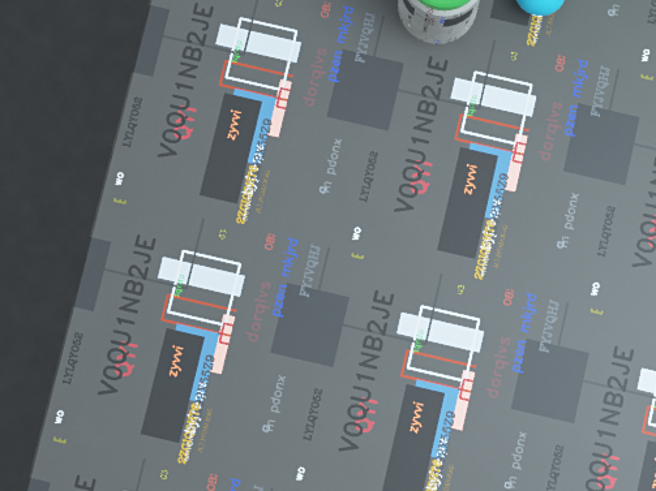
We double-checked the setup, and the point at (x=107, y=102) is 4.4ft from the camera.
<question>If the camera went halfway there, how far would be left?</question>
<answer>2.2ft</answer>
